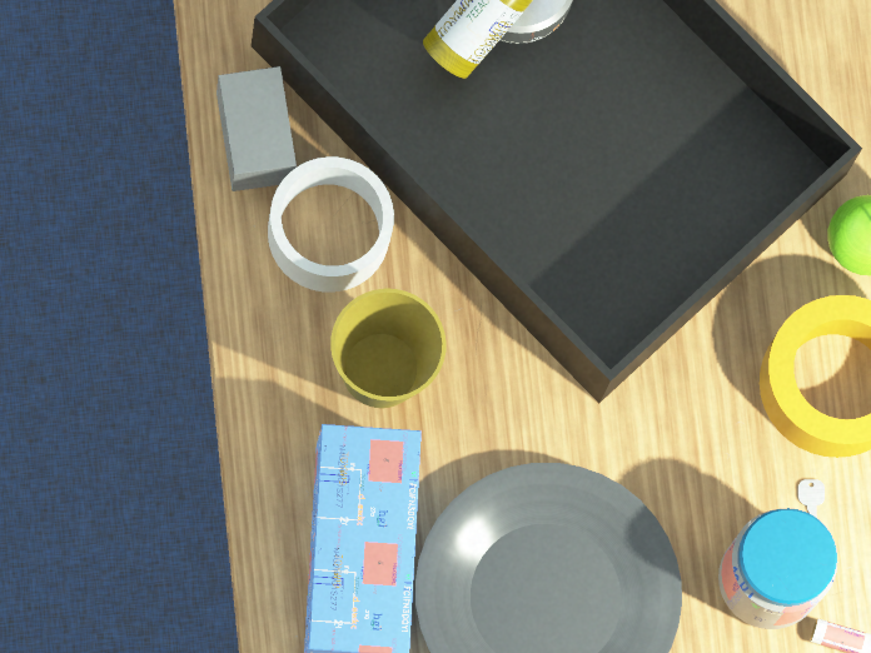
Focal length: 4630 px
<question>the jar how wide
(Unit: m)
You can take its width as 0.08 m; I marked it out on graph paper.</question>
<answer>0.08</answer>
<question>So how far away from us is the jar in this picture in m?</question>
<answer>3.55</answer>
